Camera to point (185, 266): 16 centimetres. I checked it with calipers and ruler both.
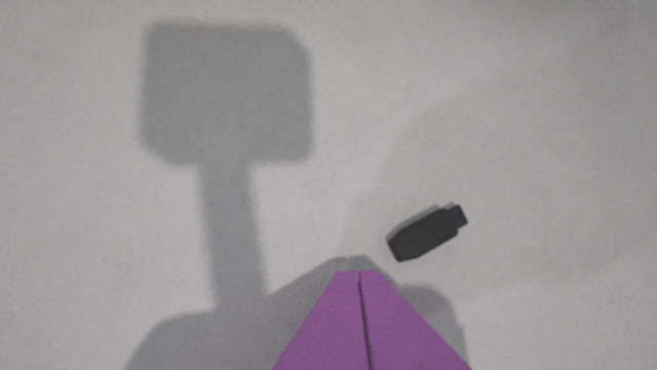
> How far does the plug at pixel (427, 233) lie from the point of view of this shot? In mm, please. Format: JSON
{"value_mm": 180}
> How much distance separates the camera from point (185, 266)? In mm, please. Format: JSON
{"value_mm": 160}
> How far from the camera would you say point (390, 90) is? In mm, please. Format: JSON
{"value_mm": 204}
